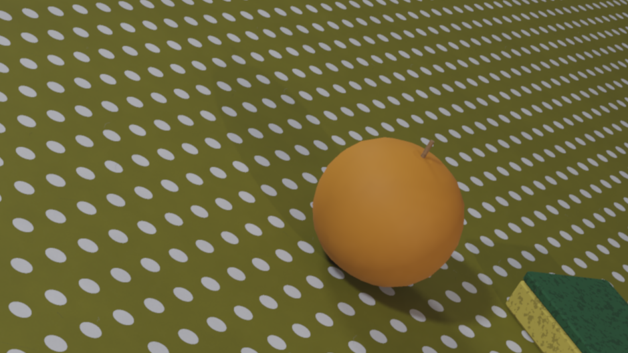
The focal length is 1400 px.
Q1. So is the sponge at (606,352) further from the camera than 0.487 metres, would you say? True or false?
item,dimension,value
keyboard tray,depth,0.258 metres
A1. true

